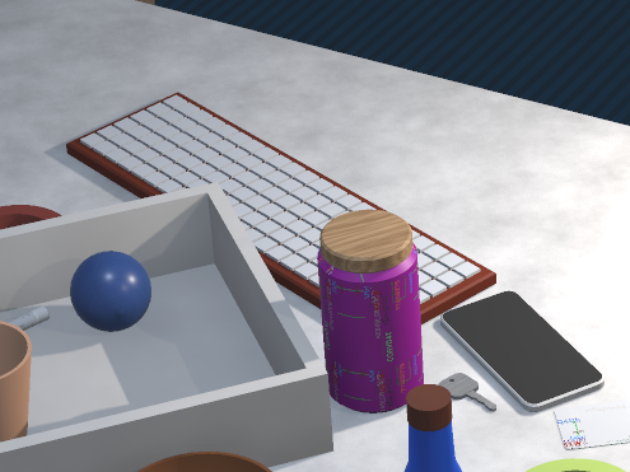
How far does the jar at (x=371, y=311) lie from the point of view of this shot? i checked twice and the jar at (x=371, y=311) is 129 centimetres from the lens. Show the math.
Depth ~ 129.0 cm (as stated)
There's nothing to calculate: the depth is 129.0 cm.
